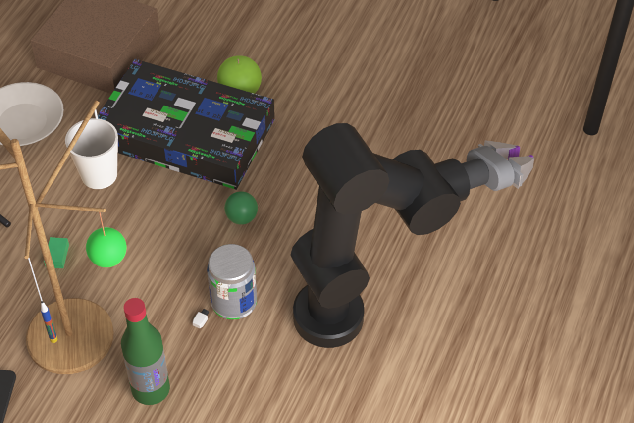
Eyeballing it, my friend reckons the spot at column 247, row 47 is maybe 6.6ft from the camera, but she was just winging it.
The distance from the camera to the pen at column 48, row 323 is 5.8ft.
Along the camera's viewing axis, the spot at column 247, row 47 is 7.8ft out.
